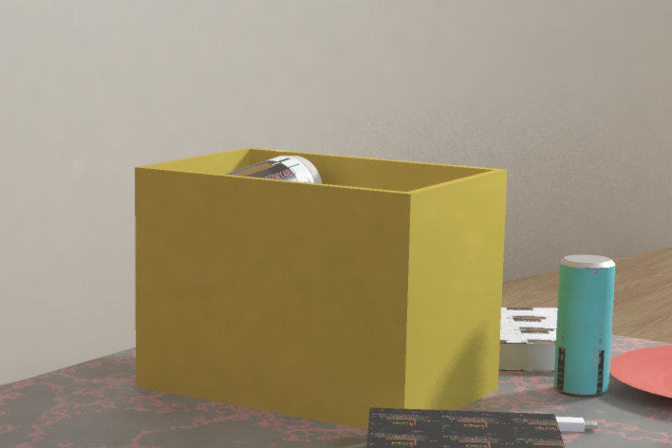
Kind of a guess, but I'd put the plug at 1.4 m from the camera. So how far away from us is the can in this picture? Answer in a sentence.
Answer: The can sits 1.64 m from the camera.
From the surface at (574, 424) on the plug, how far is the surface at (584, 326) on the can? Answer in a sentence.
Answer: The surface at (574, 424) on the plug and the surface at (584, 326) on the can are 0.14 m apart.
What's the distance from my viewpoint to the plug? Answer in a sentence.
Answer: The camera sees the plug at a depth of 1.54 m.
